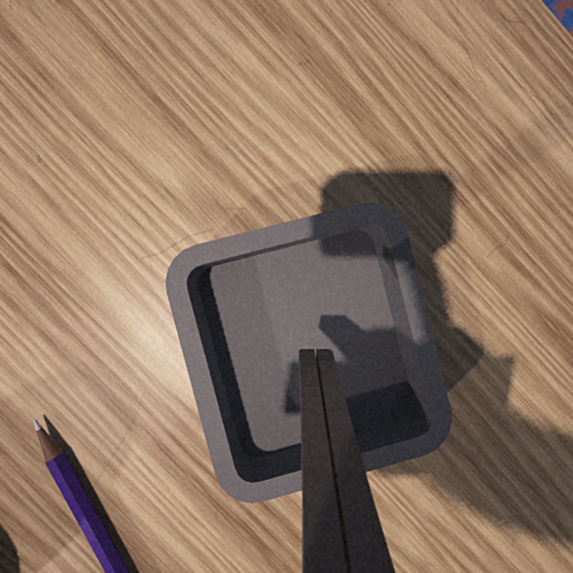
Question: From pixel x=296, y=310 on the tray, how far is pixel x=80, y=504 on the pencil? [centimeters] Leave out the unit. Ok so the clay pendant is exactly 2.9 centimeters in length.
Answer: 12.4

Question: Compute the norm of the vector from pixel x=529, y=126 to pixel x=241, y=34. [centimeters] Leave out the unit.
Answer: 13.9

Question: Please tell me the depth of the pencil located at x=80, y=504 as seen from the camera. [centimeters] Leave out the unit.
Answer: 13

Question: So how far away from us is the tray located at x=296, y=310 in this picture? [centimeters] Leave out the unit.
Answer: 13.6

